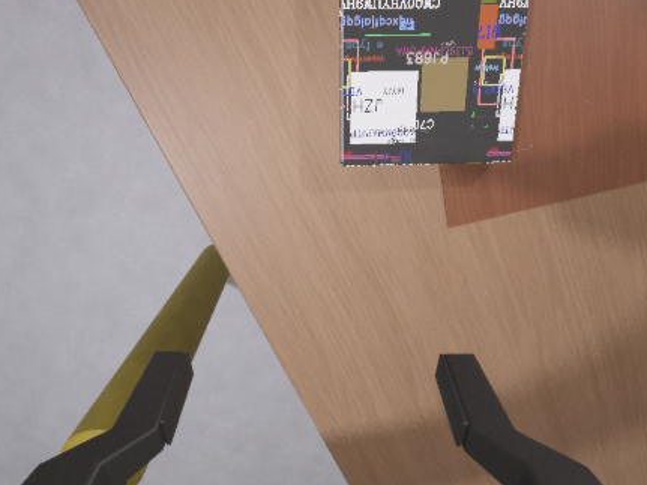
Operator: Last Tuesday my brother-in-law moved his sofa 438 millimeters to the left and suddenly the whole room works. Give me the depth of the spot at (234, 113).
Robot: roughly 369 millimeters
